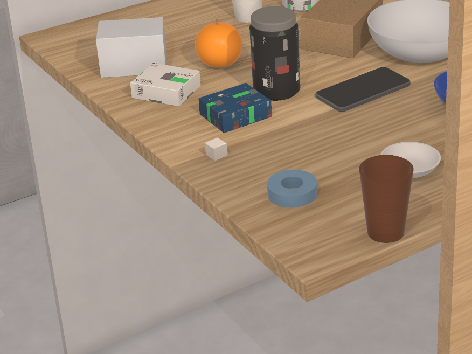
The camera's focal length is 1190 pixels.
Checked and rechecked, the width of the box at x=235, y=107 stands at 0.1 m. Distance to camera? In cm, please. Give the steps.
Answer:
Physical size = 10.0 cm (from the question)
Opposite edges: (204, 117), (265, 97)
Size in pixels = √((265 − 204)² + (117 − 97)²) = 64 px
Distance from the camera = focal length × physical size ÷ size in pixels = 1190 × 10.0 ÷ 64 = 185.9 cm
